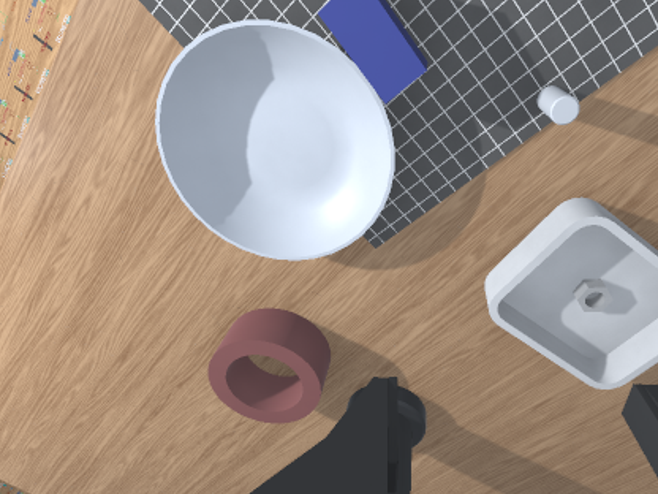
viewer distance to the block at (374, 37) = 10 inches
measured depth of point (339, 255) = 16 inches
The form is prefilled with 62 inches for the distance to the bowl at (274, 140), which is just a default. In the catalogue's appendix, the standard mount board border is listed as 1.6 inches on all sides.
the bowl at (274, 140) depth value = 14 inches
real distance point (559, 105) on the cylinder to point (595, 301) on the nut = 8 inches
